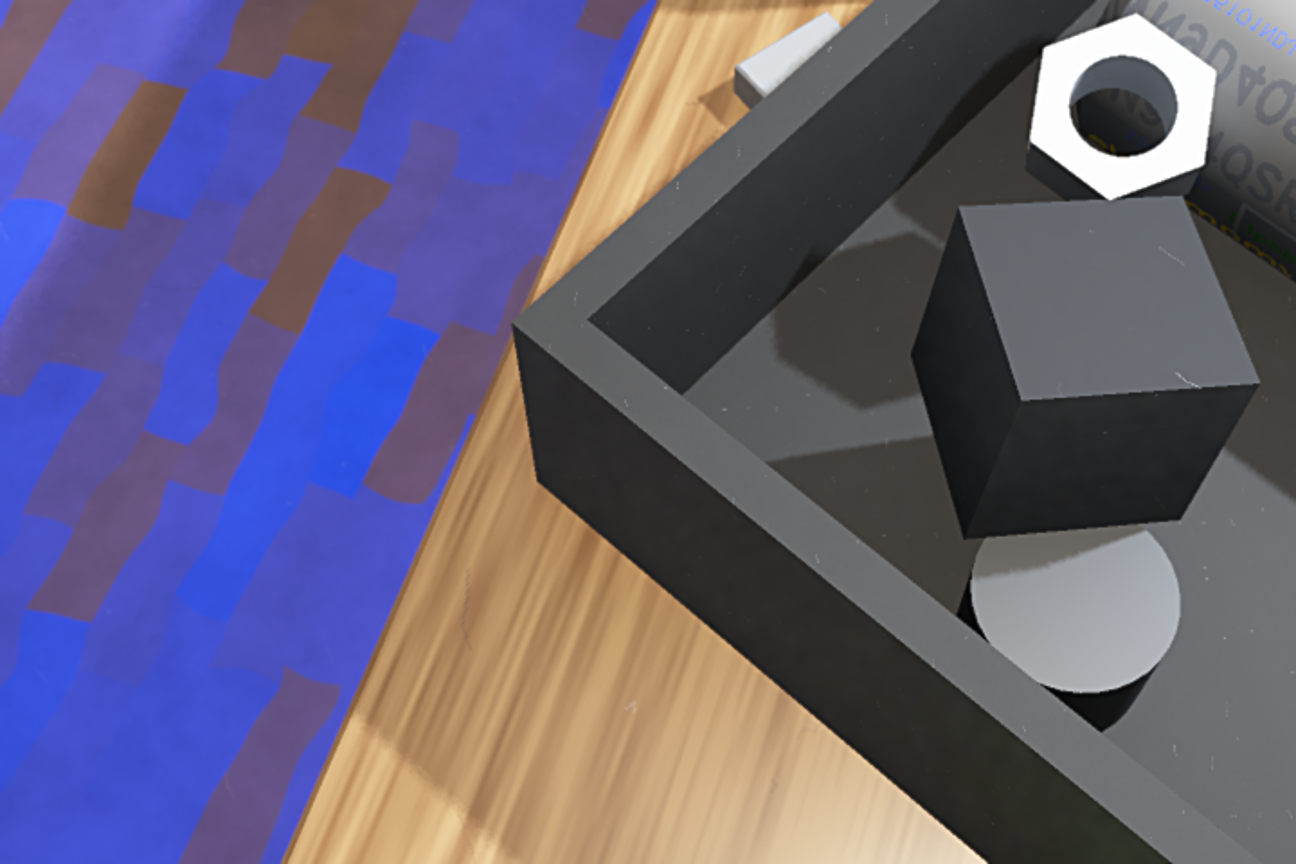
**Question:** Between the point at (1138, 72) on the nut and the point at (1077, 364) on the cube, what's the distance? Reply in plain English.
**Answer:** About 9.4 cm apart.

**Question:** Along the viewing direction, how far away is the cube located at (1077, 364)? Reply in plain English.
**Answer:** Somewhere near 36.8 cm.

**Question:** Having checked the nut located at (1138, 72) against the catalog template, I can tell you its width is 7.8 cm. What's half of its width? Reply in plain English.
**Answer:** Going by the figure you gave, it's 3.9 cm.

